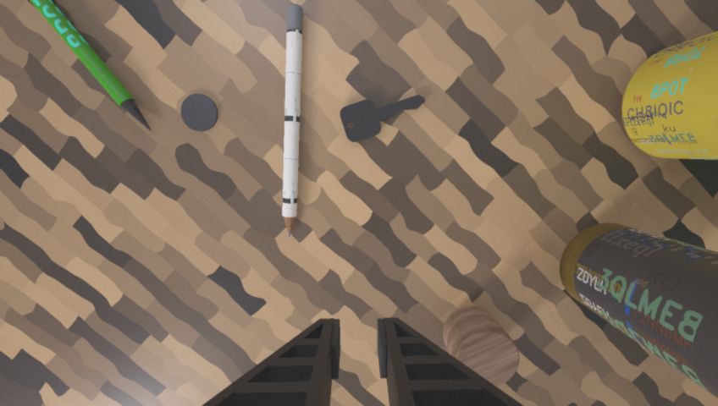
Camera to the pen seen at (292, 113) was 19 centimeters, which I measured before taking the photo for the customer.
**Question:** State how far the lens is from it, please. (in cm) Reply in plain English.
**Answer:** The z-distance from the camera to the pen seen at (292, 113) is 19 centimeters.

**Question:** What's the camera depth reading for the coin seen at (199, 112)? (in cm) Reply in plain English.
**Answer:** The camera sees the coin seen at (199, 112) at a depth of 20 centimeters.

